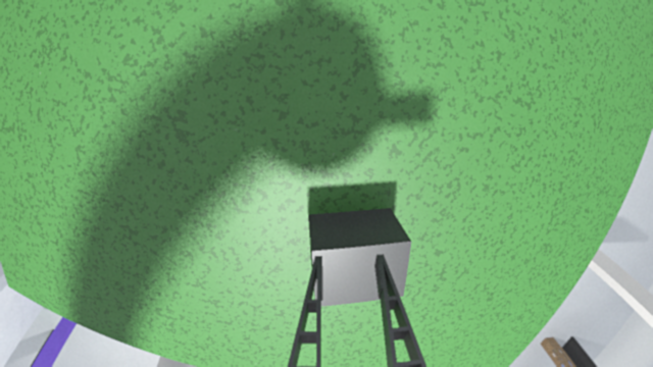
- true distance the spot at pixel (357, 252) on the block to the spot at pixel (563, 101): 22 cm
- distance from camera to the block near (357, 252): 18 cm
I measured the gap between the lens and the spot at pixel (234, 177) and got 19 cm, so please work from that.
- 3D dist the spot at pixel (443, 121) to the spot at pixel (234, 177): 14 cm
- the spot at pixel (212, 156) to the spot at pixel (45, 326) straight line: 226 cm
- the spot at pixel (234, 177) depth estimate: 19 cm
